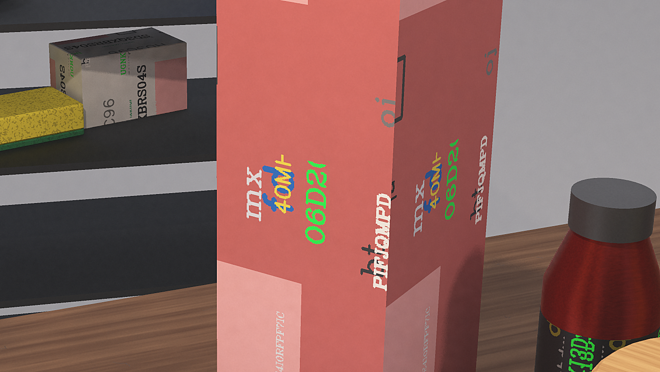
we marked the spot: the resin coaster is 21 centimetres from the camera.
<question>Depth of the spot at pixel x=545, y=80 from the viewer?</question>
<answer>357.5 centimetres or so.</answer>
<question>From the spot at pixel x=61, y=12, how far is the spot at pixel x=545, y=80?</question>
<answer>I get 238.6 centimetres.</answer>
